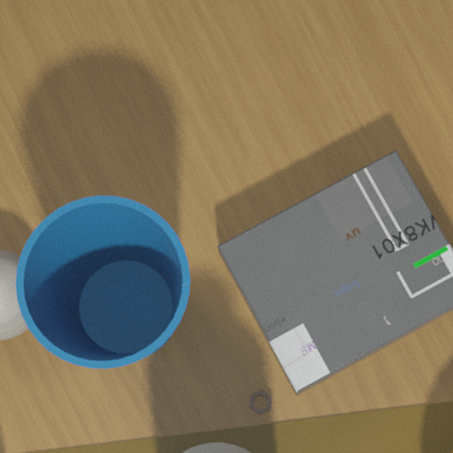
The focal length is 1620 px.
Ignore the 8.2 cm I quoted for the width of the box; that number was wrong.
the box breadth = 9 cm
